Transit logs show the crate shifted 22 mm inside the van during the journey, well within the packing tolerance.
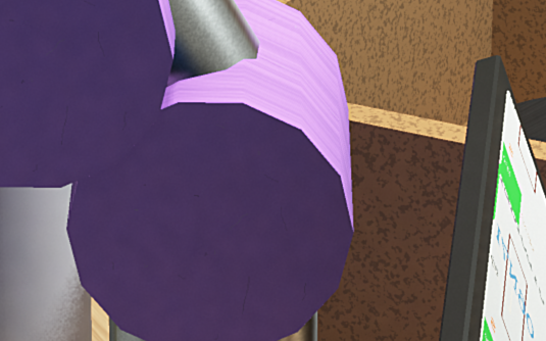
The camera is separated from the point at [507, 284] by 998 mm.
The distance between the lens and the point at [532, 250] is 1052 mm.
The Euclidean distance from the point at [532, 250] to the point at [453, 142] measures 199 mm.
